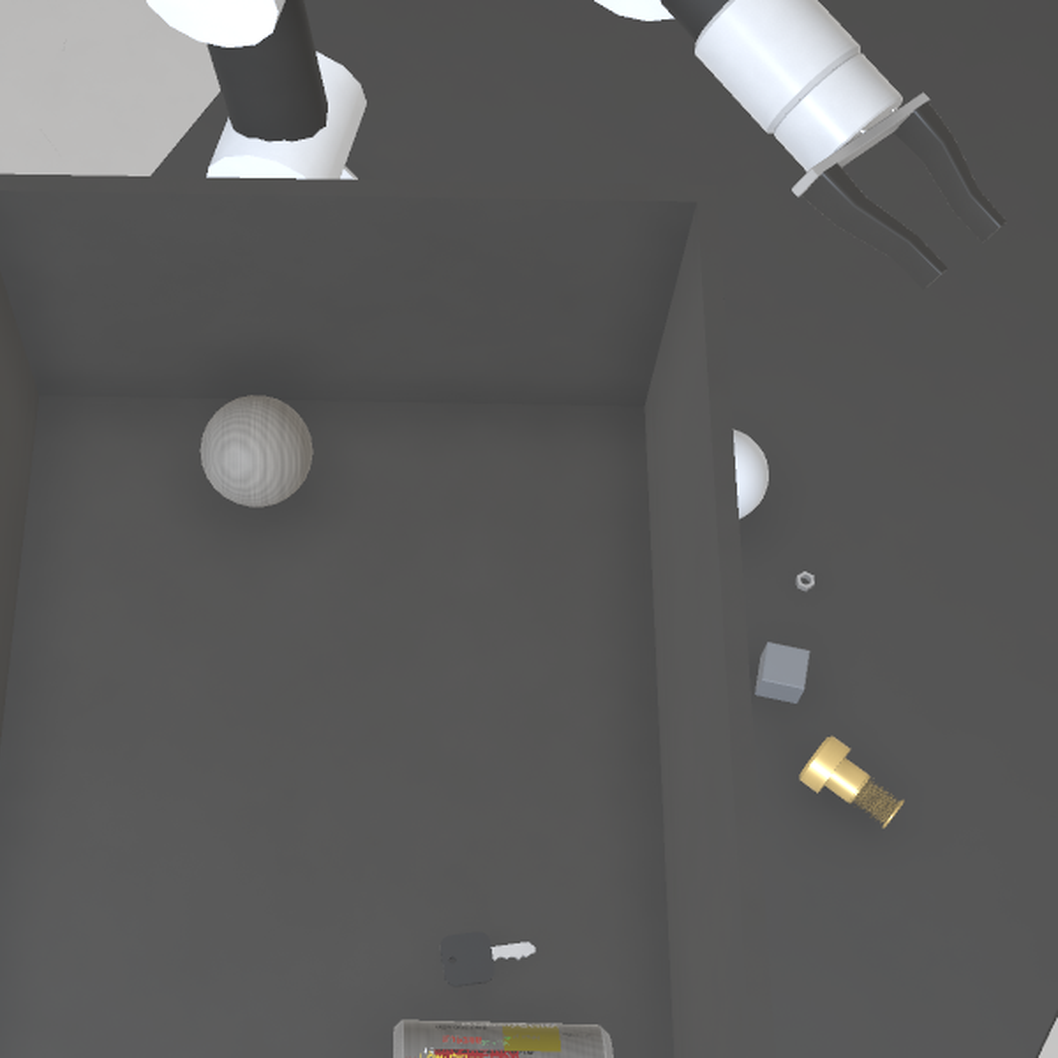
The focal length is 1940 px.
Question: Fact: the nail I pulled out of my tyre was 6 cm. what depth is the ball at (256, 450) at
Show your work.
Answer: Actual size ≈ 6.4 cm
Endpoints: (201, 450), (311, 450)
Size in the image = 311 - 201 = 110 px
Depth = focal length · actual size / size in the image = 1940 · 6.4 / 110 = 112.9 cm
